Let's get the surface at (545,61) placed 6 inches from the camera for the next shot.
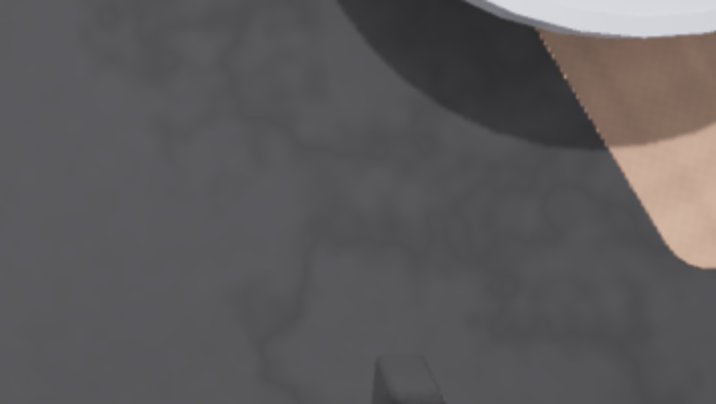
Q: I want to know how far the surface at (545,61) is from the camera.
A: About 5.9 inches
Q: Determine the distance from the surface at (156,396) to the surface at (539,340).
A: About 2.6 inches
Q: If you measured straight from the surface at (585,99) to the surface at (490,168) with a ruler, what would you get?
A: About 0.8 inches
